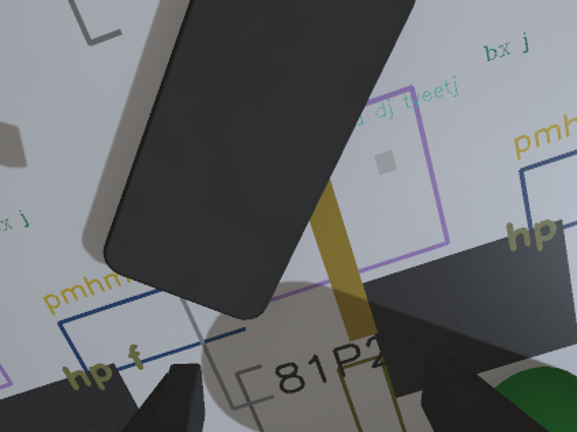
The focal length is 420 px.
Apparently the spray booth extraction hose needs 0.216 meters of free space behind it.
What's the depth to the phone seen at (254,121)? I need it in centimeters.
15.4 cm
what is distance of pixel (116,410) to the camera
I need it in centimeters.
19.7 cm
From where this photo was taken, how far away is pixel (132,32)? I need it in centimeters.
15.1 cm
